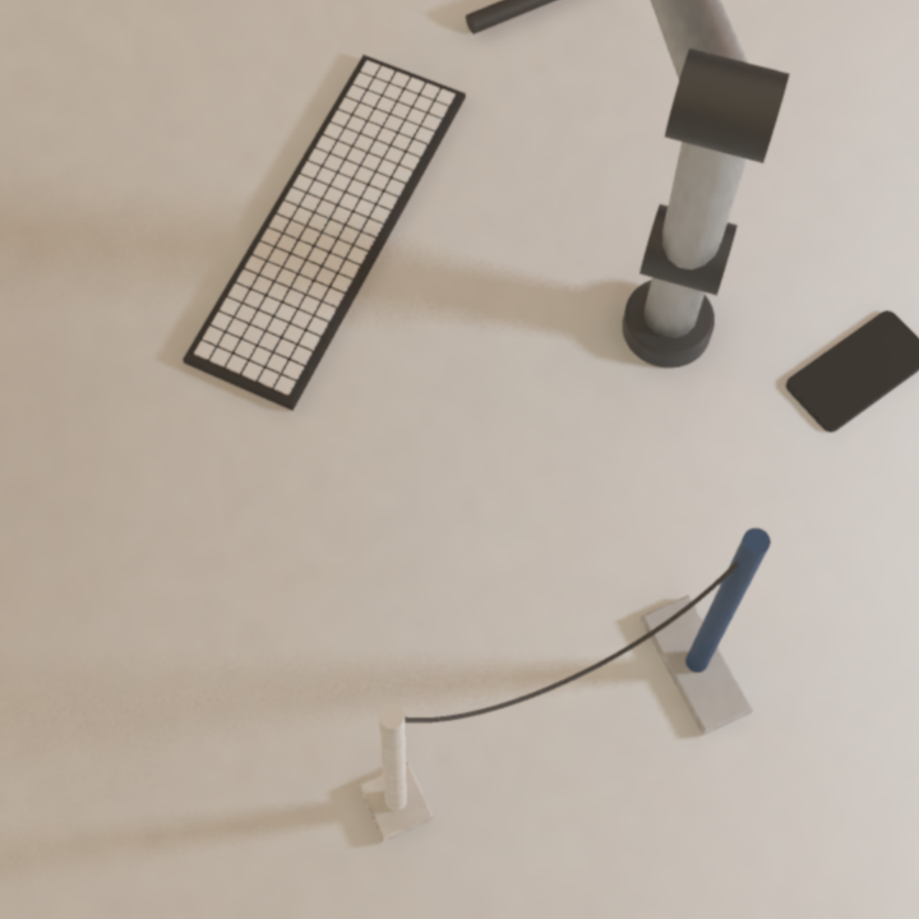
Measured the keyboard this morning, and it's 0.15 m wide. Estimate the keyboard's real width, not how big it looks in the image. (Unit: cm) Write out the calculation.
Real span ~ 15.0 cm (your figure)
So the width is 15.0 cm.
